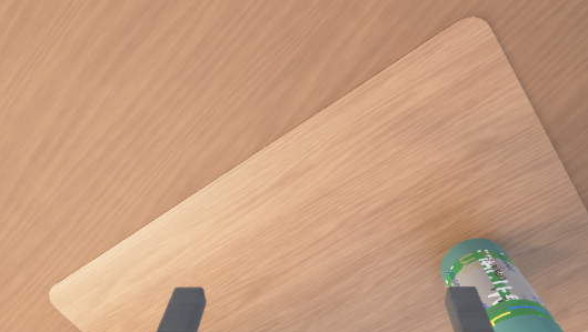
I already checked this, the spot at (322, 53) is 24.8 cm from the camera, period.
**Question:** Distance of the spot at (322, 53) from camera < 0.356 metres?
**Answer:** yes

